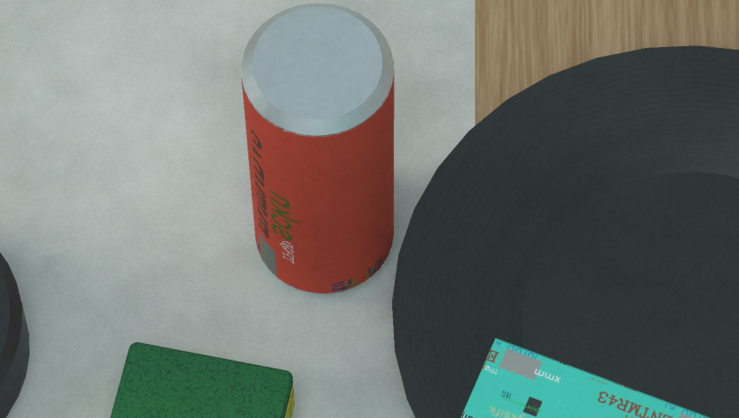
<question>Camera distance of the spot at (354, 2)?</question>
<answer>Approximately 1214 mm.</answer>
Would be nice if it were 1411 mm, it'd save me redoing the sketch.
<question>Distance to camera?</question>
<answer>Approximately 1214 mm.</answer>
